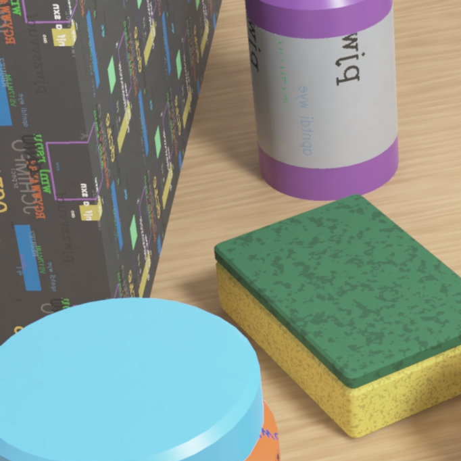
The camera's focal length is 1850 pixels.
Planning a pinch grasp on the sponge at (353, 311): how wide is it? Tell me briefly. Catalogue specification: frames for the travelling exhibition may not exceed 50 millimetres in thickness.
Somewhere near 67 millimetres.
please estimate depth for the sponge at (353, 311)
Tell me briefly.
About 623 millimetres.
